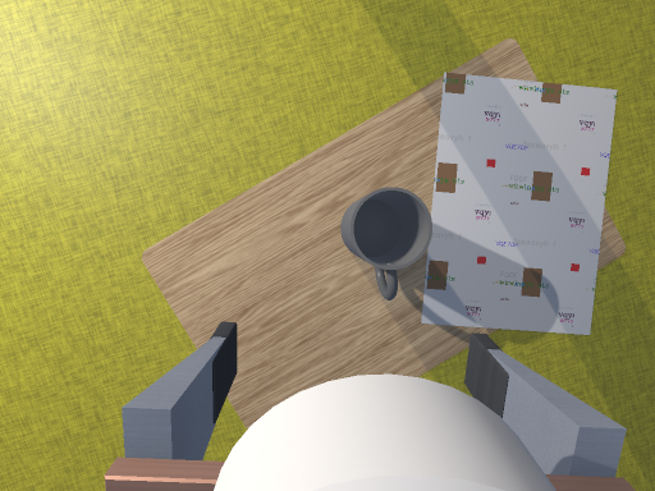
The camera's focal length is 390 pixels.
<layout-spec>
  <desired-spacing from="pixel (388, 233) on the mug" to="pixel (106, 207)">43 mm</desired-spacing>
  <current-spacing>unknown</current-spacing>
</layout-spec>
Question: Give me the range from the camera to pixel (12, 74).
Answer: Around 436 mm.

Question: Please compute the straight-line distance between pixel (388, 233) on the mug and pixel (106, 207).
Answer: Around 326 mm.

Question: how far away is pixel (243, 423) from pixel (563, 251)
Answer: Around 437 mm.

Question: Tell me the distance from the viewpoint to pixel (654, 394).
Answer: Around 486 mm.

